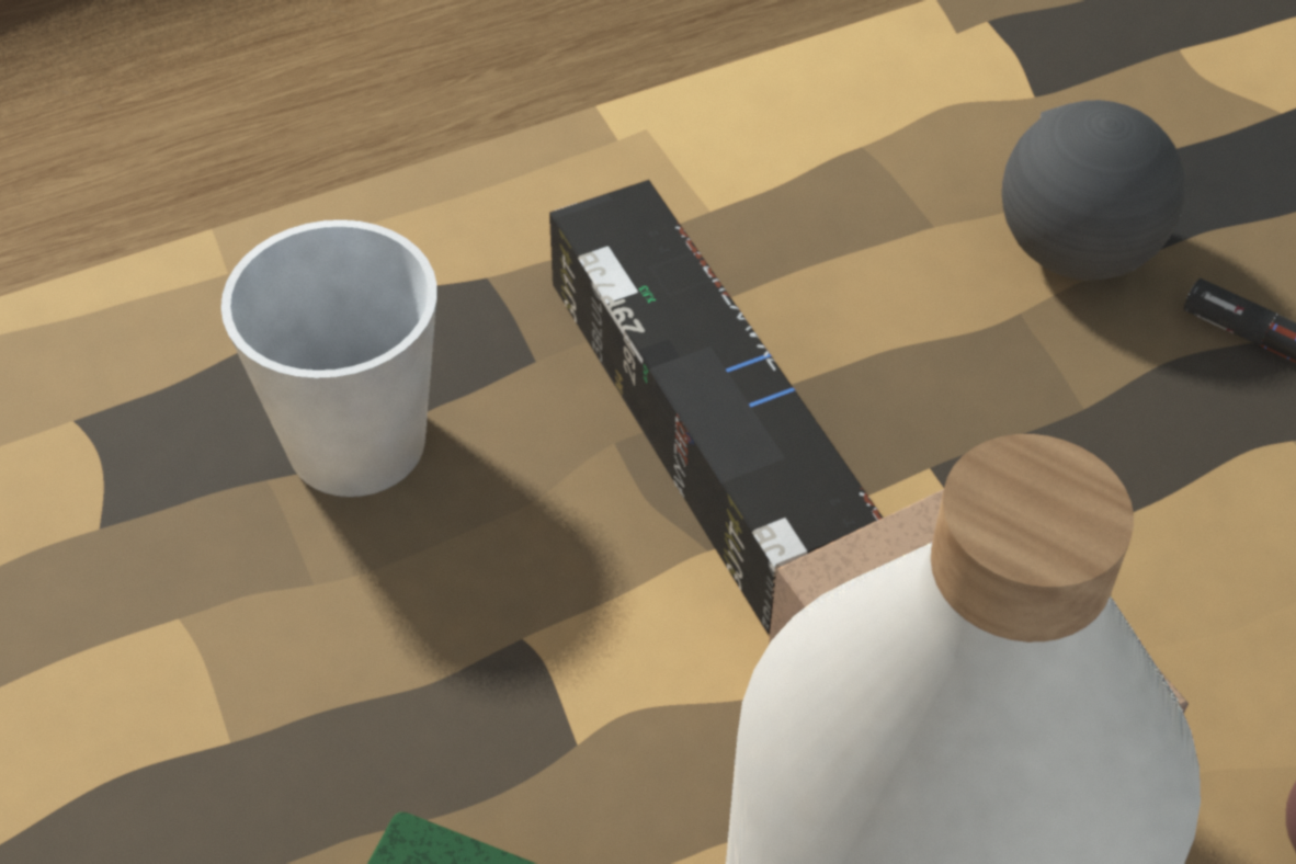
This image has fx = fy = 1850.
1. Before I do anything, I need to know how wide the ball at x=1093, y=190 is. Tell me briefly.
Around 6.9 cm across.
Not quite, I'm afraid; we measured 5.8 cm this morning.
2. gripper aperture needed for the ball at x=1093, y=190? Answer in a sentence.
It's 5.8 cm.
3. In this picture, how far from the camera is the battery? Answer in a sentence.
The depth is 60.6 cm.
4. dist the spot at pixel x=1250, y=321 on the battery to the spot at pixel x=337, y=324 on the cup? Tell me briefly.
29.6 cm
